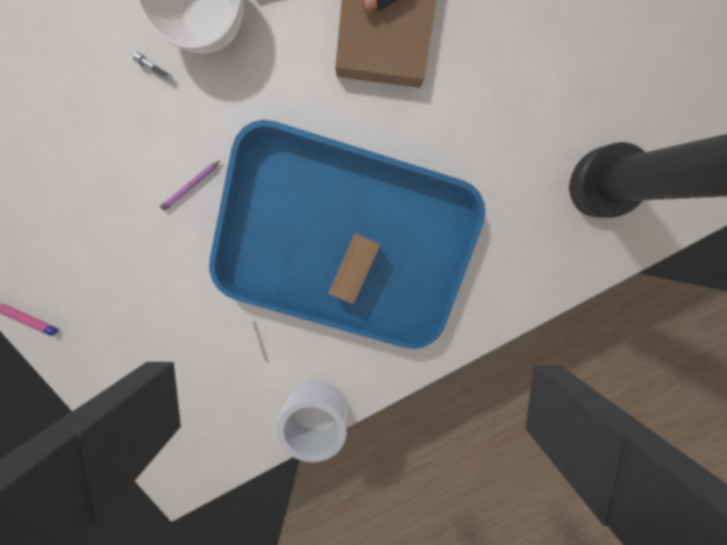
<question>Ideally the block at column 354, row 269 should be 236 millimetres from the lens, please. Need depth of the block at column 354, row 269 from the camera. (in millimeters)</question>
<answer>348 millimetres</answer>
